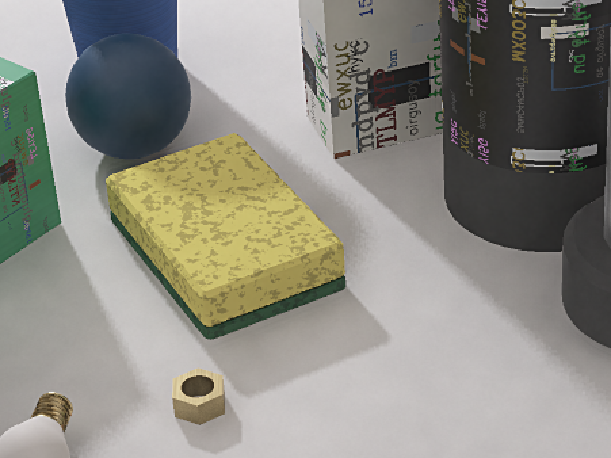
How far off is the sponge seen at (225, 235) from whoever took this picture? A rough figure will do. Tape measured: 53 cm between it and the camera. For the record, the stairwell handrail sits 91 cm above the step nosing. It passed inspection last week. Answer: From what you told me, 53 cm.
